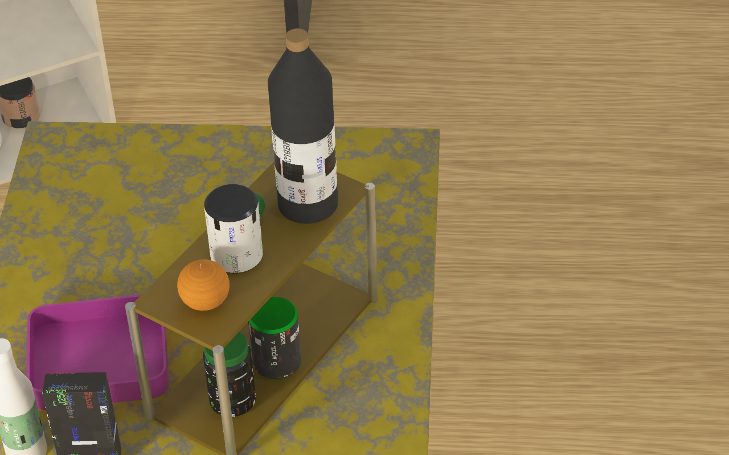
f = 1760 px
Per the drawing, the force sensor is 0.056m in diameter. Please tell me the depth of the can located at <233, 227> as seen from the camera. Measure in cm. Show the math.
Real size ≈ 12.6 cm
Edges: (228, 184), (239, 272)
Size in pixels = √((239 - 228)² + (272 - 184)²) = 89 px
Distance from the camera = focal length × real size / size in pixels = 1760 × 12.6 / 89 = 249.2 cm
